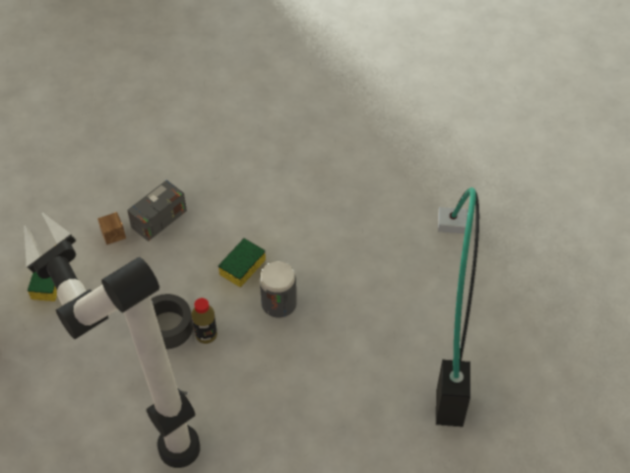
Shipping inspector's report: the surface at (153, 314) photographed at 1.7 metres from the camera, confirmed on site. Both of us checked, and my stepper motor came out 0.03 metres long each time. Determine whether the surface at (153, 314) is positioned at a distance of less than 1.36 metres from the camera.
No
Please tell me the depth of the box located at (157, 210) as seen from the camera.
About 2.34 metres
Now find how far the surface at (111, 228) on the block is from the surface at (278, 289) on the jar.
About 0.44 metres
